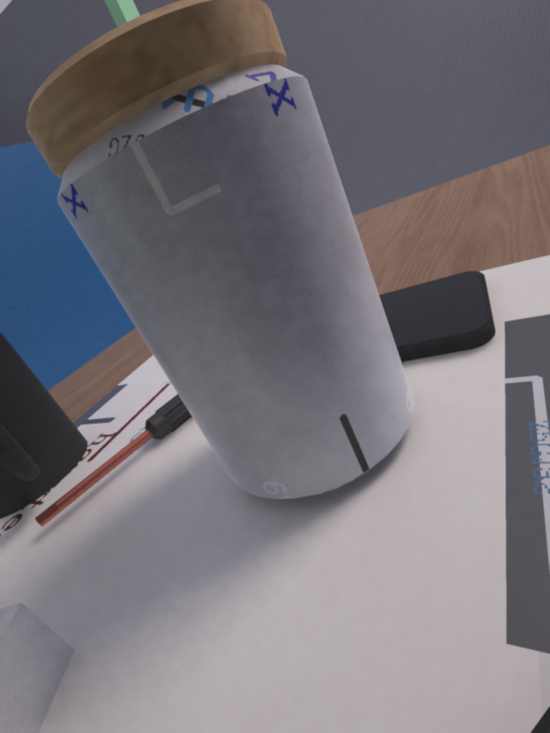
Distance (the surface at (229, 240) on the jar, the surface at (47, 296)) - 0.62 m.
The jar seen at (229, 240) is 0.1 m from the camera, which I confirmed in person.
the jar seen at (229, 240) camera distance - 0.1 m.
